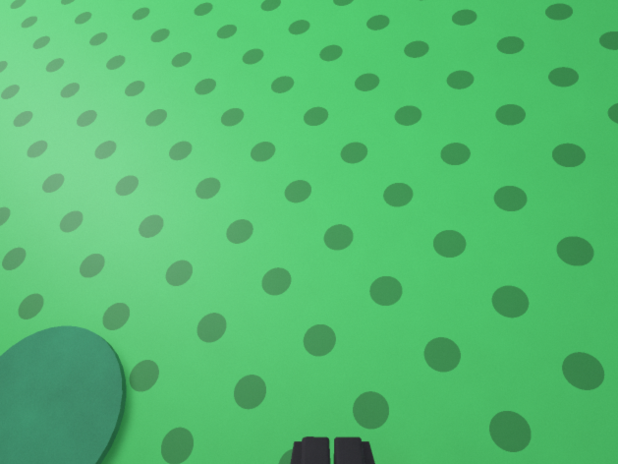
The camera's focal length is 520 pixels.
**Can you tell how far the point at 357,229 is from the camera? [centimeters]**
28 cm

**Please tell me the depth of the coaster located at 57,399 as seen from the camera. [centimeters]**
26.2 cm

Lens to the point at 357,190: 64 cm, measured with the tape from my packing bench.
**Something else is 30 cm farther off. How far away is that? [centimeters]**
94 cm

